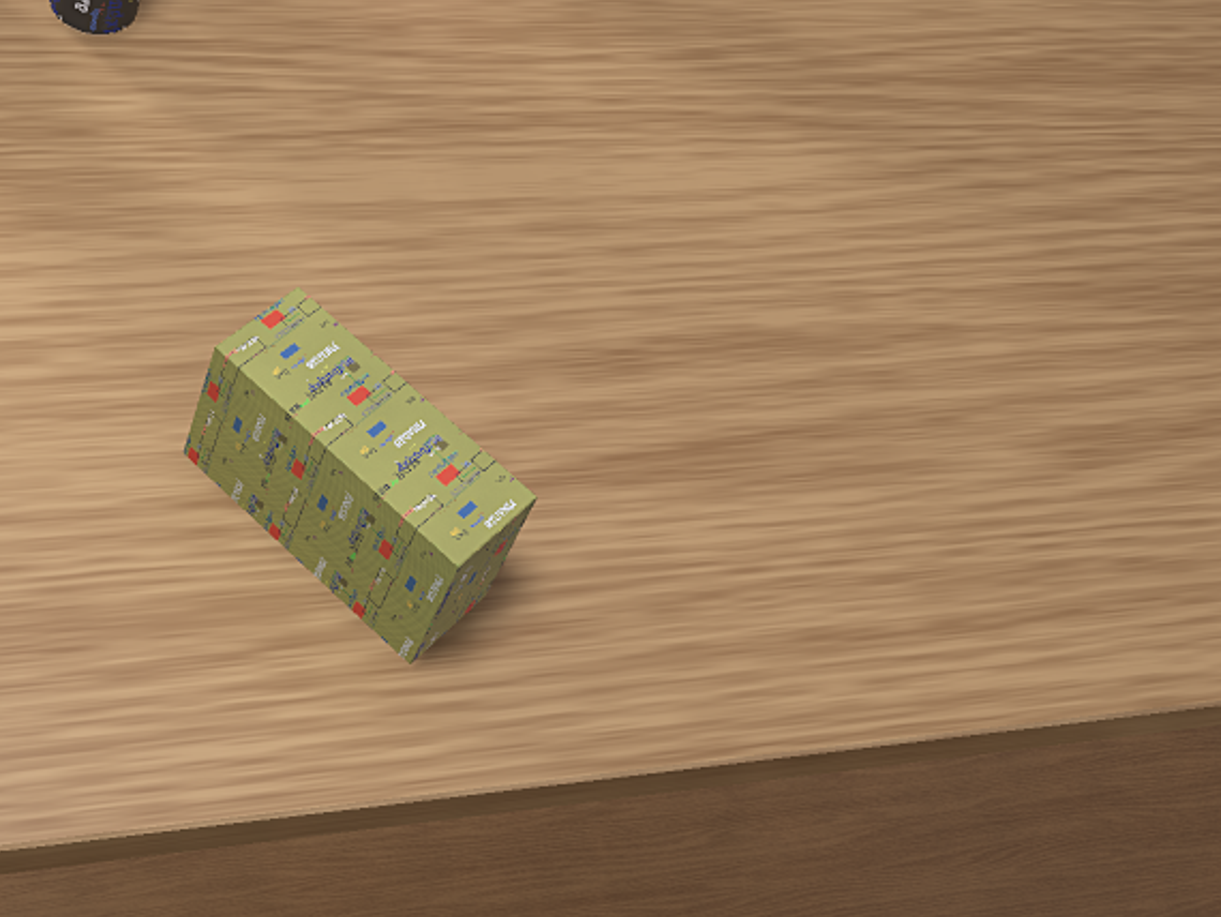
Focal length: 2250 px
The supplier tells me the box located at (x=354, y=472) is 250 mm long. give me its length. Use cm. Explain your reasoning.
Physical size: about 25.0 cm (from the question)
No estimate is needed, so the answer is 25.0 cm.
